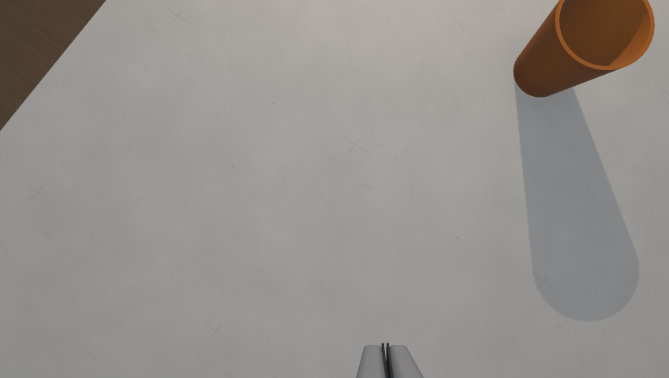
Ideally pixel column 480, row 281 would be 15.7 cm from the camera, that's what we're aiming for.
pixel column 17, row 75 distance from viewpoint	123.7 cm.
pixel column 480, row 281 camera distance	38.5 cm.
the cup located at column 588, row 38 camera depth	35.9 cm.
